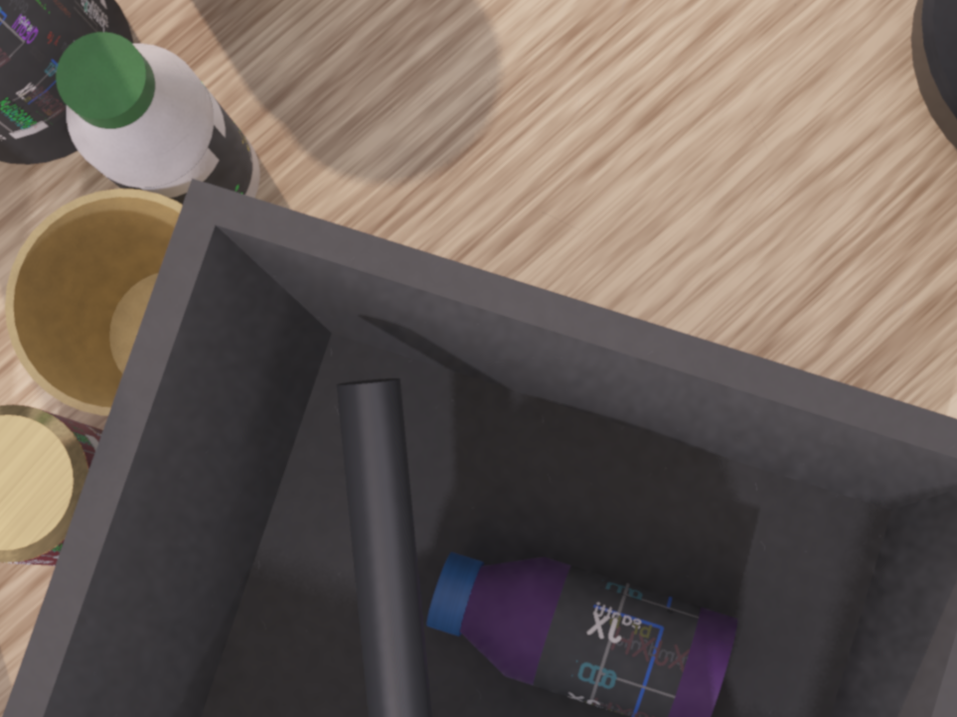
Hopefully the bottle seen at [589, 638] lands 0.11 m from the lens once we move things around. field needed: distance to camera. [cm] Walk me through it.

True size ≈ 4.7 cm
Edges: (560, 693), (598, 574)
Size in pixels = √((598 - 560)² + (693 - 574)²) = 125 px
Focal length ≈ 1840 px
Distance from the camera = focal length × true size / size in pixels = 1840 × 4.7 / 125 = 69.2 cm
